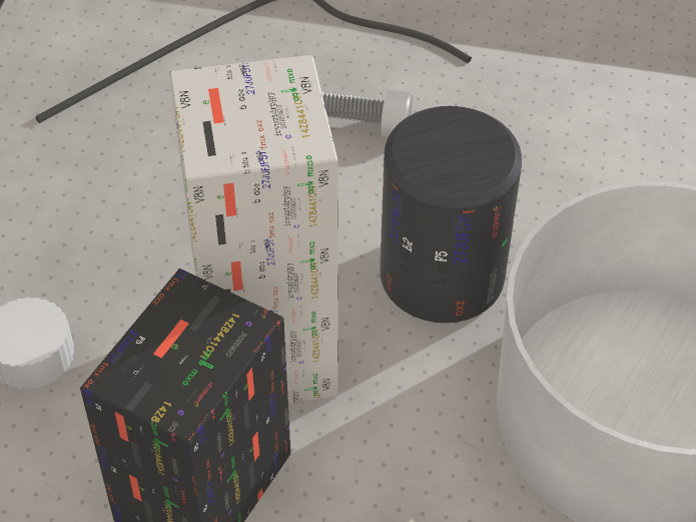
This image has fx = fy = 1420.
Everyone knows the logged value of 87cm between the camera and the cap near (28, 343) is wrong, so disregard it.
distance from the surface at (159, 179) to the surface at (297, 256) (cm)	23
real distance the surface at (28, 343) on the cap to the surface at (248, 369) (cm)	18
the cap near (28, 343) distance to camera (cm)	78
